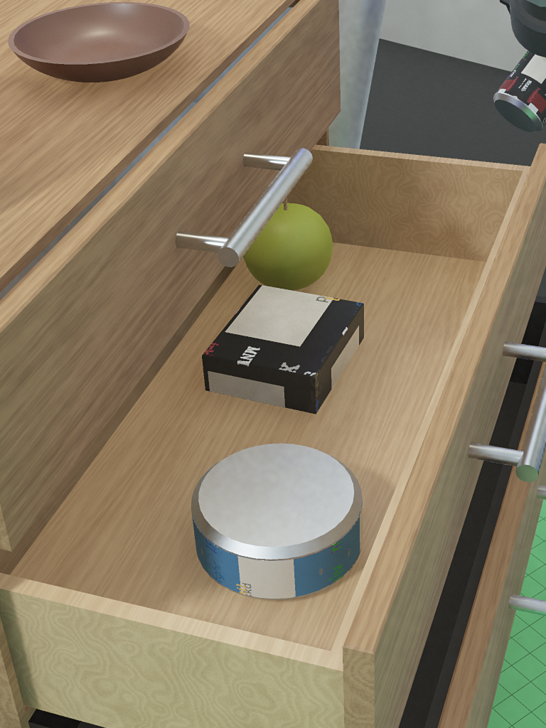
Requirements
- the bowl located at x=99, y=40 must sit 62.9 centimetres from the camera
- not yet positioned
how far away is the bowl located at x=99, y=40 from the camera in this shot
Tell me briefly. 64.5 centimetres or so.
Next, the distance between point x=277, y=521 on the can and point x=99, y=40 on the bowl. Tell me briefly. It comes to 28.4 centimetres.
